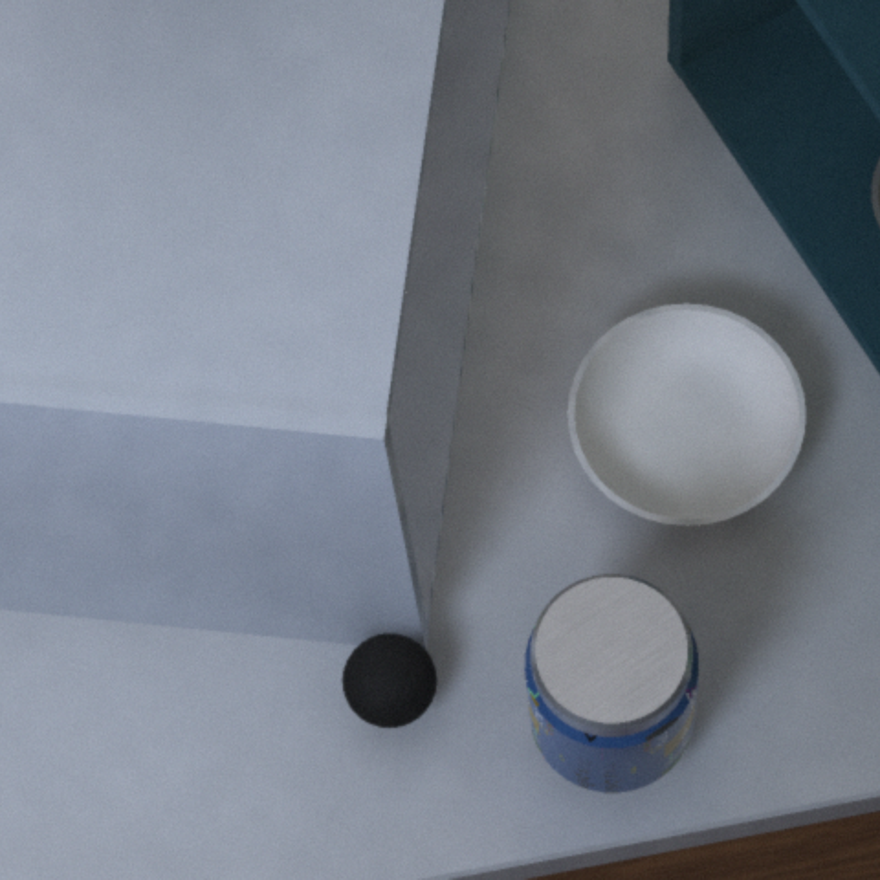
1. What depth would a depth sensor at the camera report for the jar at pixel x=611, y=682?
127 centimetres
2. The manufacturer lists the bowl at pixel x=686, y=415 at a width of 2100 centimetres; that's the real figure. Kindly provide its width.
About 10 centimetres, going by the photo. Is 2100 centimetres a typo?
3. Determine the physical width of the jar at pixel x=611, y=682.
7 centimetres
